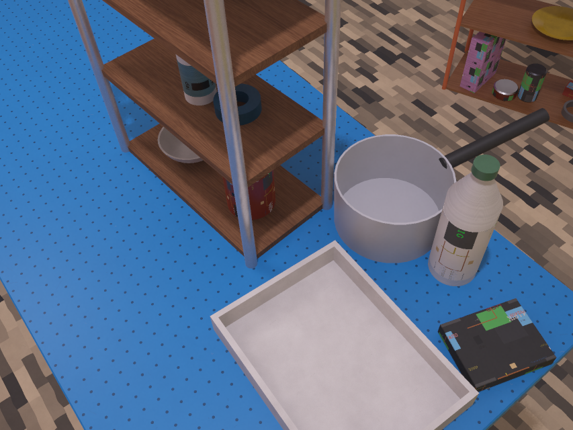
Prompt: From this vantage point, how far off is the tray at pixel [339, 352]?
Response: About 76.4 cm

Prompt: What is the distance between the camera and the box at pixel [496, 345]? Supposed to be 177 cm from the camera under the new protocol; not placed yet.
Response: About 74.3 cm

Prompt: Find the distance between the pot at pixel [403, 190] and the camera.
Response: About 92.9 cm

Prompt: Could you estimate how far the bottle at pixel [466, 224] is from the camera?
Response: About 71.5 cm

